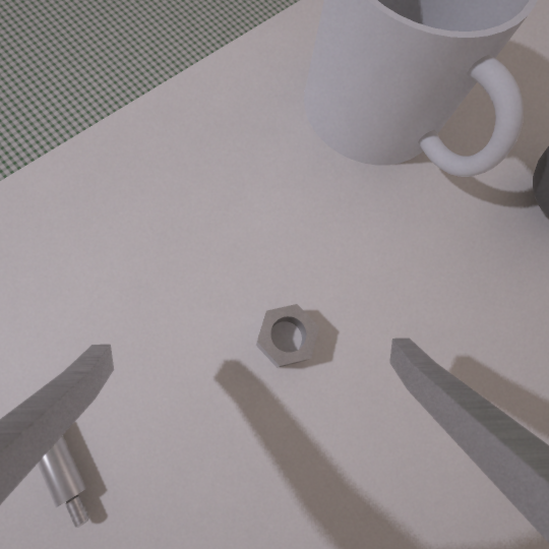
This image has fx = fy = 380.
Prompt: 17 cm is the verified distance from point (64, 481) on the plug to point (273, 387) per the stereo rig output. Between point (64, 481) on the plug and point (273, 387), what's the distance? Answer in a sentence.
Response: The vector from point (64, 481) on the plug to point (273, 387) has a length of 17 cm.

